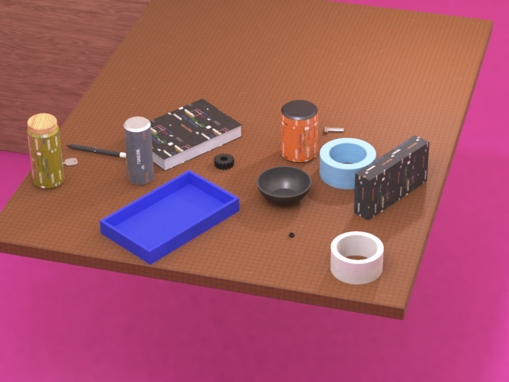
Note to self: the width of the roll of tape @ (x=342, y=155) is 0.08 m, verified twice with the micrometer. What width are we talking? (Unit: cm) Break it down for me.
Physical size: about 8.0 cm (given)
So the width is 8.0 cm.
